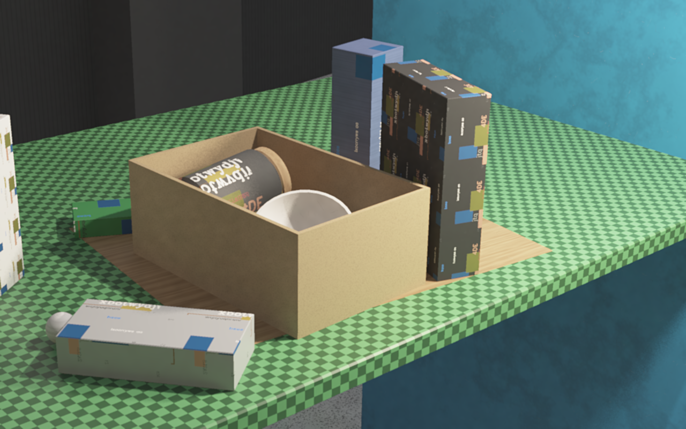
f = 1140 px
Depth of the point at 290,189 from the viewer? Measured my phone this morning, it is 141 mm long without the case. The camera is 1388 mm from the point at 290,189.
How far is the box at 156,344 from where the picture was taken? It's about 1095 mm away.
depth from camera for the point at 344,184 It's roughly 1377 mm from the lens.
